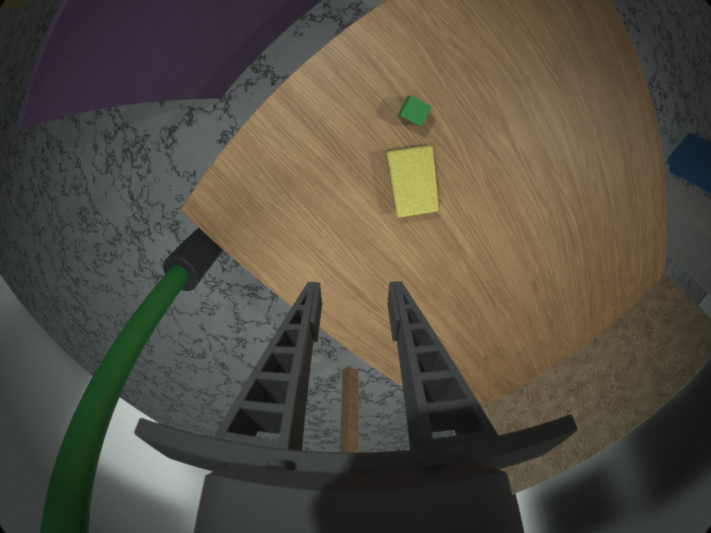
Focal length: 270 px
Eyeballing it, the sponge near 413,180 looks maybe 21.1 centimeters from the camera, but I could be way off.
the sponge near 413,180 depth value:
38.7 centimeters
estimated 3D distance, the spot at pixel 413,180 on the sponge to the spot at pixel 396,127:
8.4 centimeters
